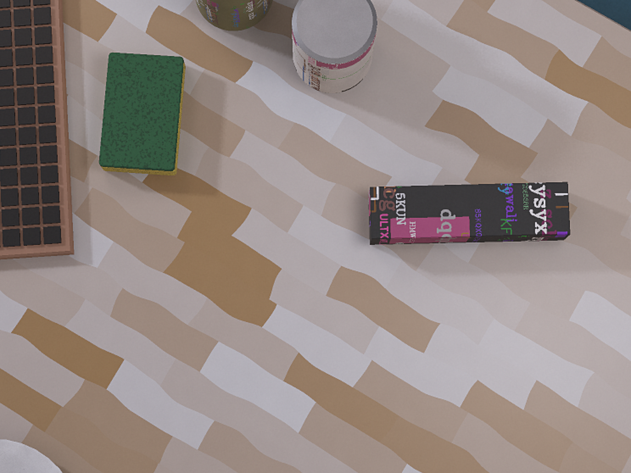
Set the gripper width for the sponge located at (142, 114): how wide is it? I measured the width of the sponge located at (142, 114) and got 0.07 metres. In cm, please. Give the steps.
Physical size ≈ 7.0 cm, as given
There's nothing to calculate: the width is 7.0 cm.
